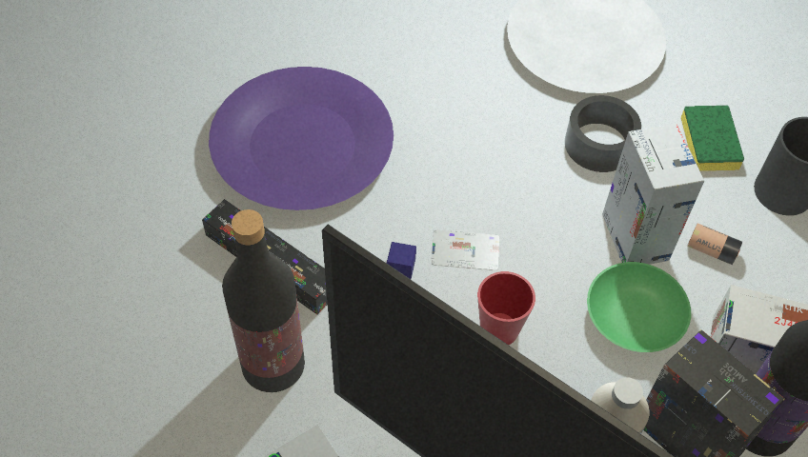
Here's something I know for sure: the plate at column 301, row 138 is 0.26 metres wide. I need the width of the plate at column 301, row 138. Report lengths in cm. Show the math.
Actual size ≈ 26.0 cm (as stated)
No estimate is needed, so the answer is 26.0 cm.
